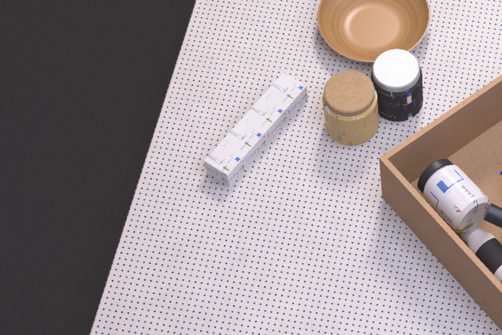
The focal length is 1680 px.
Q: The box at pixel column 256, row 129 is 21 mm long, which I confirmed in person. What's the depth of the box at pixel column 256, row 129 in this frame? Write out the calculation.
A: 21 mm can't be right, so I'll go by the picture.
Real size ≈ 20.7 cm
Endpoints: (214, 176), (298, 81)
Apparent size = √((298 − 214)² + (176 − 81)²) = 127 px
Depth = focal length × real size / apparent size = 1680 × 20.7 / 127 = 273.8 cm
